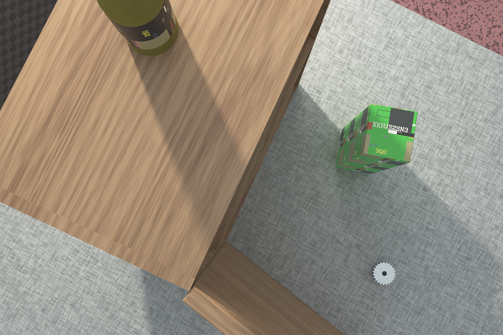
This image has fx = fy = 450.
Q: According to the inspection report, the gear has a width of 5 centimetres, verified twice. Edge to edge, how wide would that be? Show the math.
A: Real size = 5.0 cm (as stated)
No estimate is needed, so the answer is 5.0 cm.
